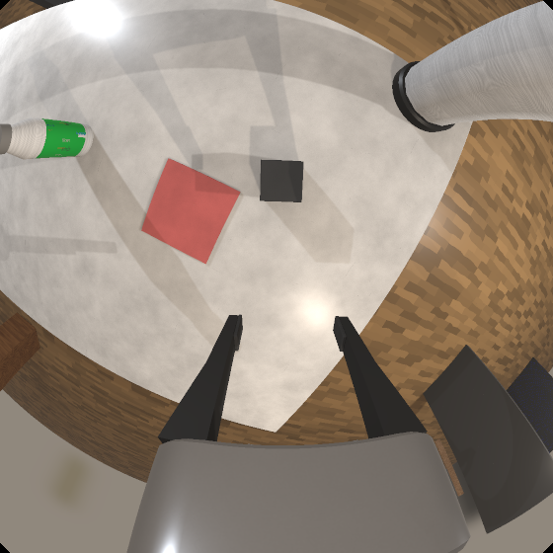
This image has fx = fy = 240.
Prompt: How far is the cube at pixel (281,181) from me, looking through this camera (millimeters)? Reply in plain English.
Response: 202 mm or so.

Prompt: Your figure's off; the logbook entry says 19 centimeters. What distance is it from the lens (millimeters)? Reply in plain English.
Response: You said it's 190 mm.

